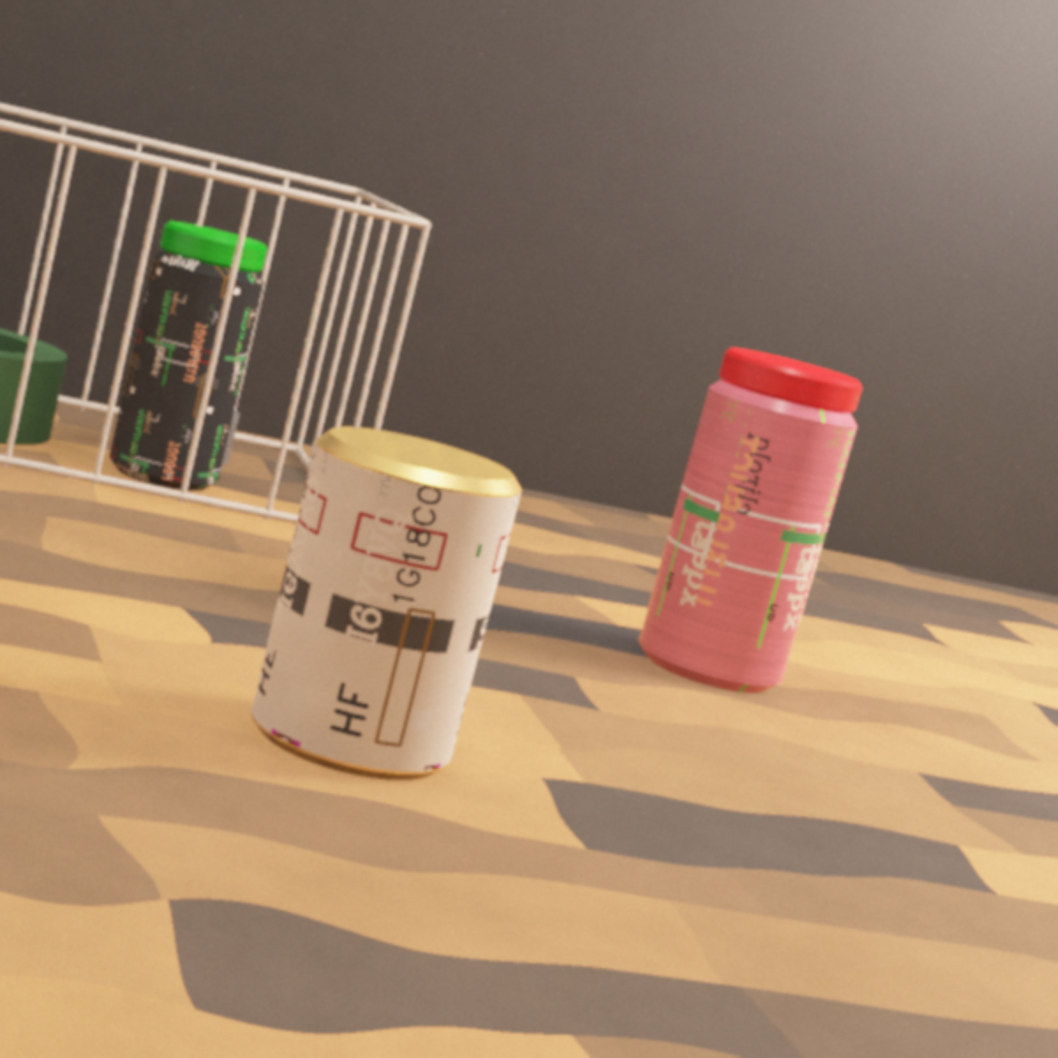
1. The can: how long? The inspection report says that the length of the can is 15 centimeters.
15 centimeters
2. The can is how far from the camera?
85.4 centimeters
